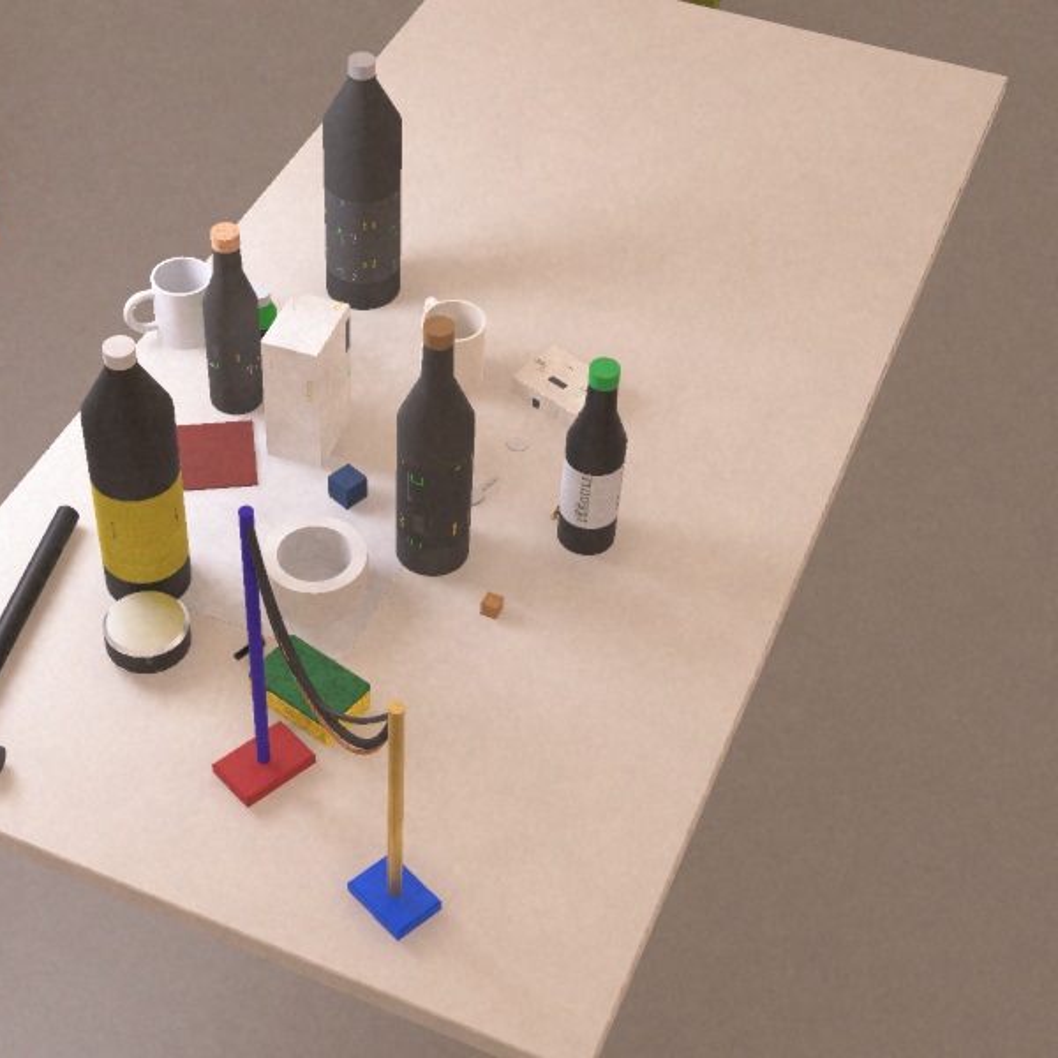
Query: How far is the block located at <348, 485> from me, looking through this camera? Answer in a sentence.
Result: Relative to the camera, the block located at <348, 485> sits at a depth of 1.99 meters.
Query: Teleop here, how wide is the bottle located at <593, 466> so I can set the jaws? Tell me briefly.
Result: Width-wise, the bottle located at <593, 466> comes in at 0.06 meters.
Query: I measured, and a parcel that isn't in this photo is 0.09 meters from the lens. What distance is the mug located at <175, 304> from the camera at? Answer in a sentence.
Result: Relative to the camera, the mug located at <175, 304> sits at a depth of 2.13 meters.
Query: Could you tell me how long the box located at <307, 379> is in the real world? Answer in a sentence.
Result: The longest visible dimension of the box located at <307, 379> is 0.18 meters.
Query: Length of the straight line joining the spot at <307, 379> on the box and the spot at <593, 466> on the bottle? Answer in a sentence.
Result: The Euclidean distance from the spot at <307, 379> on the box to the spot at <593, 466> on the bottle measures 0.31 meters.
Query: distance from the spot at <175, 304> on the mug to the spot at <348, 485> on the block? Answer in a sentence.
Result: Measured point to point, the spot at <175, 304> on the mug and the spot at <348, 485> on the block are 0.32 meters apart.
